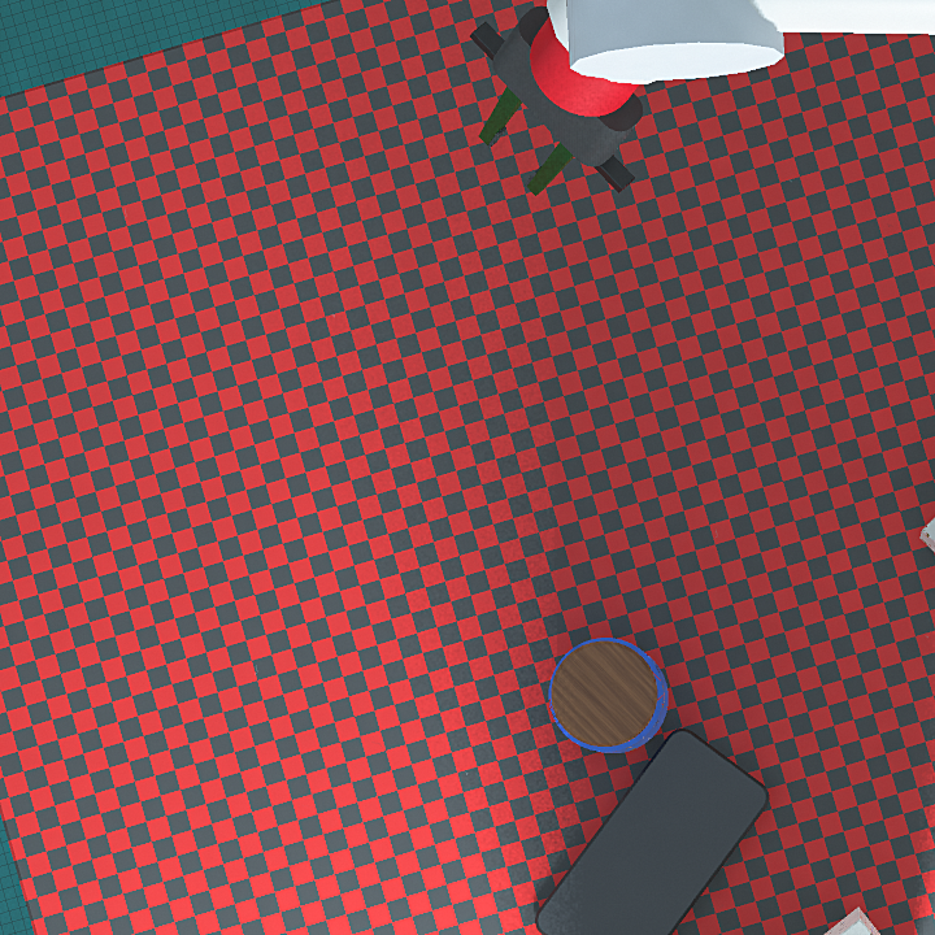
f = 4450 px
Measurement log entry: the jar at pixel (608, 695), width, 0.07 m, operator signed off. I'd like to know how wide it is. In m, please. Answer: 0.07 m
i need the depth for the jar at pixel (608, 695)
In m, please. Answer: approximately 2.57 m
